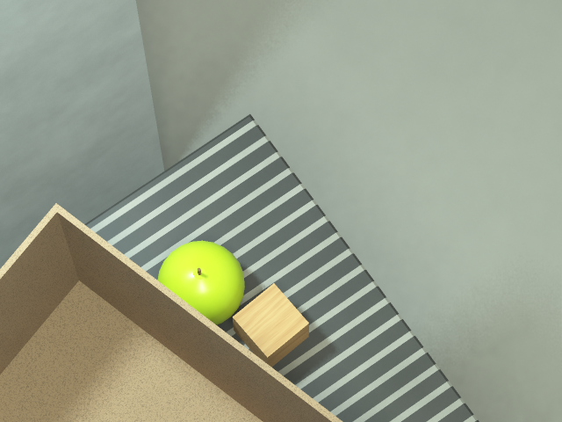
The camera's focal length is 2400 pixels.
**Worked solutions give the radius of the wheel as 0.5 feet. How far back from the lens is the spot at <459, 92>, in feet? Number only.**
8.1

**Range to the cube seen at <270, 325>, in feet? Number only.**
5.5

